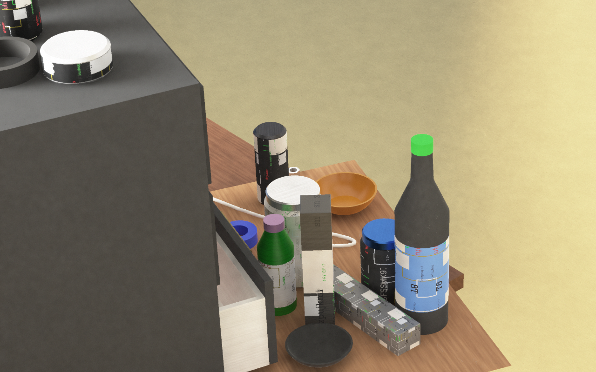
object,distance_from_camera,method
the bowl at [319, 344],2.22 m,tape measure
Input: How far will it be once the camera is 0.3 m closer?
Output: 1.92 m
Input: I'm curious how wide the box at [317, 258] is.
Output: 0.04 m
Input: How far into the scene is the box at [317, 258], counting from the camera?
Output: 2.18 m
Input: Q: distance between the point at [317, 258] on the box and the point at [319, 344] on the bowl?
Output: 0.13 m
